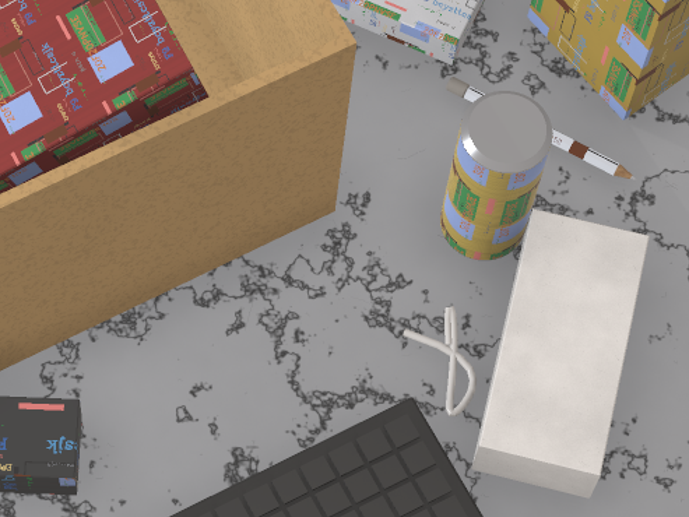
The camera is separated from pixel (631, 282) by 1.49 meters.
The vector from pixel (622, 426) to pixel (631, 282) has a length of 0.09 meters.
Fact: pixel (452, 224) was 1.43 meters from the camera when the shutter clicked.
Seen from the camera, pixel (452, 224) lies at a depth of 1.43 meters.
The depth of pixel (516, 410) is 1.37 meters.
